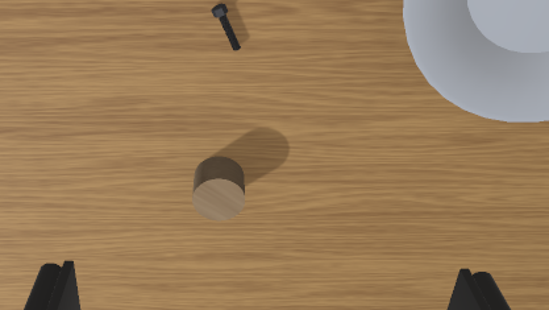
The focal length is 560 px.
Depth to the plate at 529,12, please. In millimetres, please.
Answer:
270 millimeters
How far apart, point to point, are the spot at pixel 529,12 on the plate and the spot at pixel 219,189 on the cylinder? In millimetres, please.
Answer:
170 millimeters
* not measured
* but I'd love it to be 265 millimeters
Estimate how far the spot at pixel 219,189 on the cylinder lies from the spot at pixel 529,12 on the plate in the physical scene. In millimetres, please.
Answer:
170 millimeters
